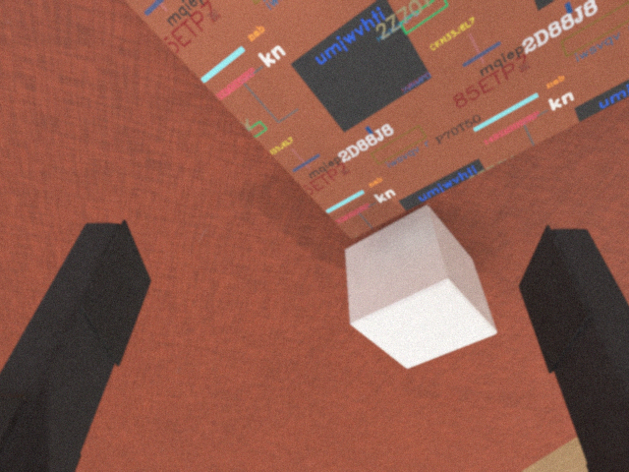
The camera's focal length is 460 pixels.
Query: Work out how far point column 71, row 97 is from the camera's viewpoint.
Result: 209 millimetres
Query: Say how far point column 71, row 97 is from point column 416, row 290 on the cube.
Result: 181 millimetres
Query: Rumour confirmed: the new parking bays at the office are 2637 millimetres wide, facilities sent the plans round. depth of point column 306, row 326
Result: 329 millimetres
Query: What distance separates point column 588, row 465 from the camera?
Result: 92 millimetres
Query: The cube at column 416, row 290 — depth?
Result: 219 millimetres
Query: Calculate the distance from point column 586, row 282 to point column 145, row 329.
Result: 300 millimetres
